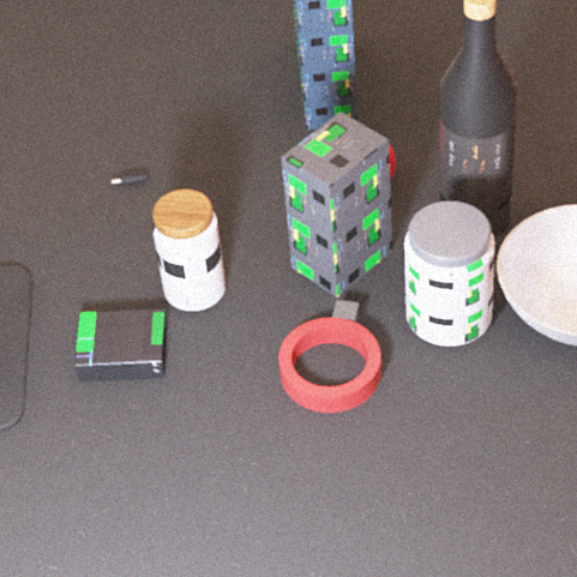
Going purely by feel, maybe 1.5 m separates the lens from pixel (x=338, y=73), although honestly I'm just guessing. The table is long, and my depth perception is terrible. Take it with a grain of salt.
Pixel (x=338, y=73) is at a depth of 1.76 m.
